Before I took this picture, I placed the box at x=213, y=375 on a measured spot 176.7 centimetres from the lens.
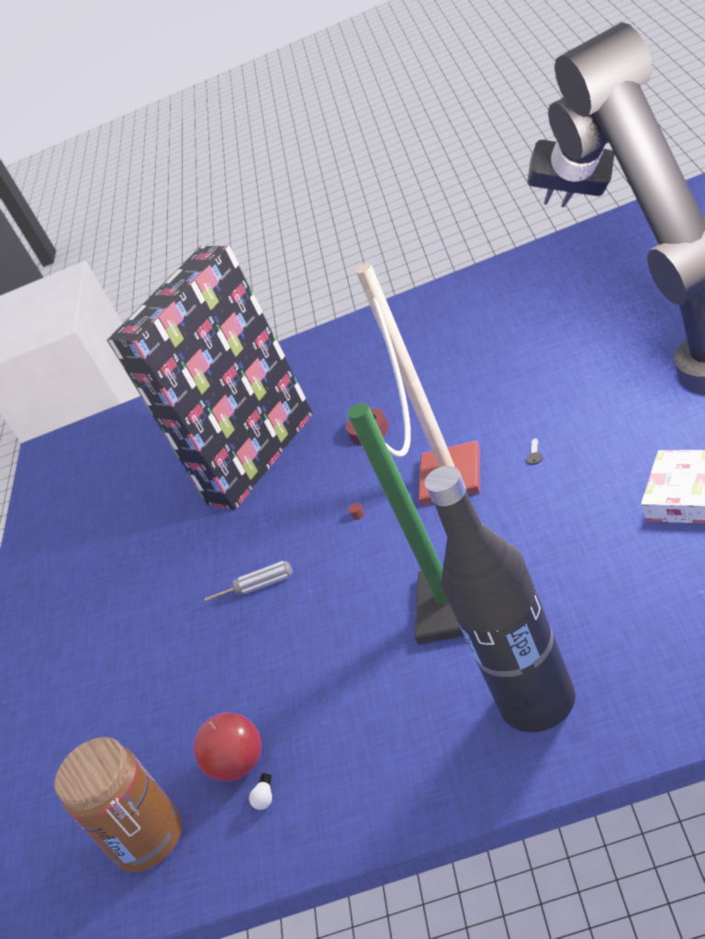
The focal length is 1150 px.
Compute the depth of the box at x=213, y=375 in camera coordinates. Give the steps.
Depth = 176.7 cm (from the question)
Answer: 176.7 cm
